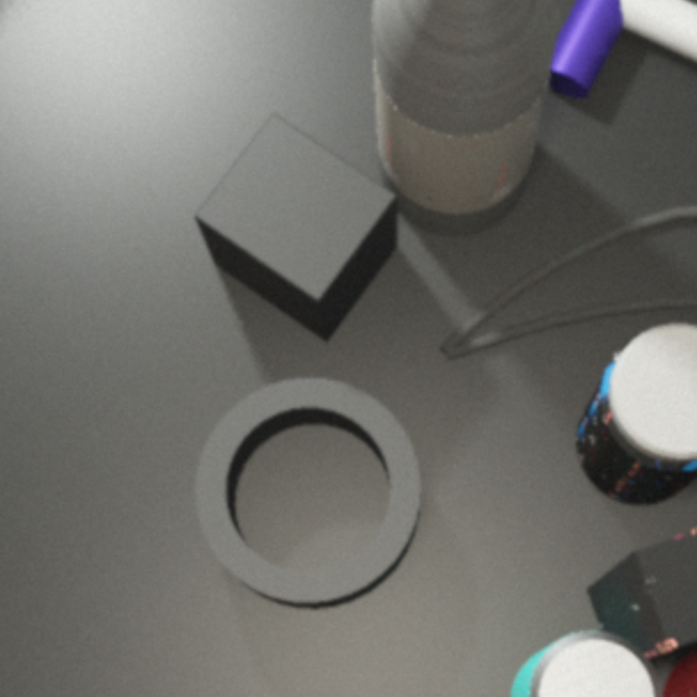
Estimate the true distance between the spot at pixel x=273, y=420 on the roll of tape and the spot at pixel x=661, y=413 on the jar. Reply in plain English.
A straight line from the spot at pixel x=273, y=420 on the roll of tape to the spot at pixel x=661, y=413 on the jar would be 19.8 cm long.
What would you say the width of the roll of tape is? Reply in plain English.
The width of the roll of tape is 10.2 cm.
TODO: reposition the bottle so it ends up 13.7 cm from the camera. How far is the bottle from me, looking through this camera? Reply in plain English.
In camera coordinates, the bottle has a depth of 66 cm.
